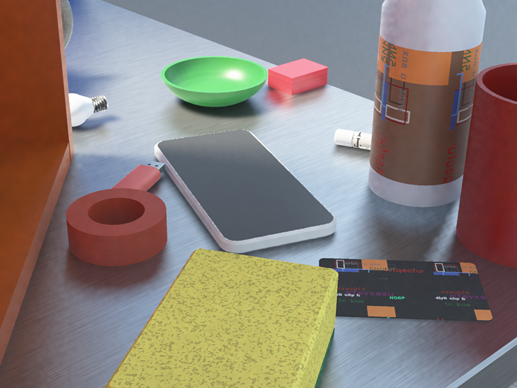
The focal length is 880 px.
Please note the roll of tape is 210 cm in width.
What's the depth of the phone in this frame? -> It's about 54.1 cm away.
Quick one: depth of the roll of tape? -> Depth: 47.1 cm.
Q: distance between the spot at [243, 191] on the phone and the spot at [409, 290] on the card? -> Roughly 13 cm in a straight line.
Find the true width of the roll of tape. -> 210 cm can't be right. It looks like about 5.4 cm.
